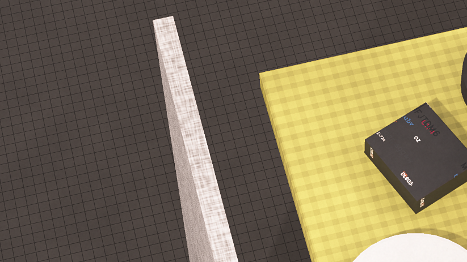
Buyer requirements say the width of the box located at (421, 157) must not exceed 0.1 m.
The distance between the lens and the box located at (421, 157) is 1.64 m.
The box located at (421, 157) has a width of 0.08 m.
